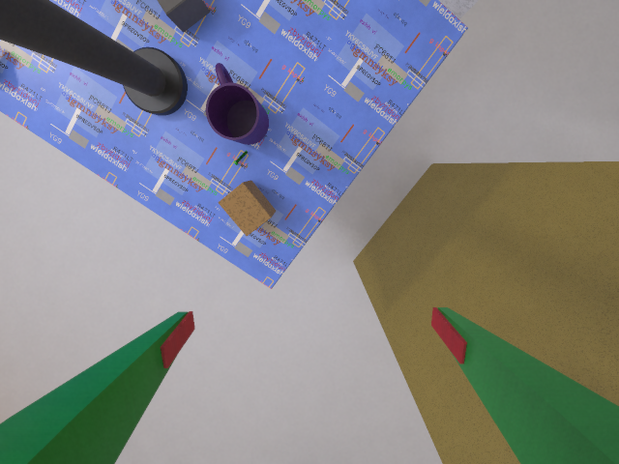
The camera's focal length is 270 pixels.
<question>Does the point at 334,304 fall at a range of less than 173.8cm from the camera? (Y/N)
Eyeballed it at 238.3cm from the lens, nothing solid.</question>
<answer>Y</answer>
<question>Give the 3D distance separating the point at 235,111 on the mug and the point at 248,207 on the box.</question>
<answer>approx. 15.6cm</answer>
